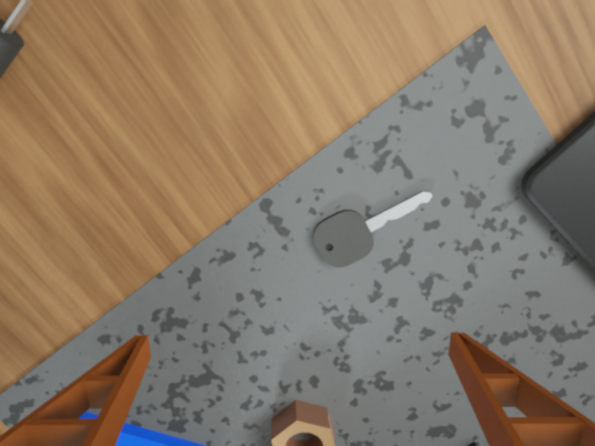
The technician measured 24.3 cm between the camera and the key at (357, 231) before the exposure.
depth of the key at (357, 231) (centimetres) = 24.3
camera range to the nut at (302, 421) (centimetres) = 26.2
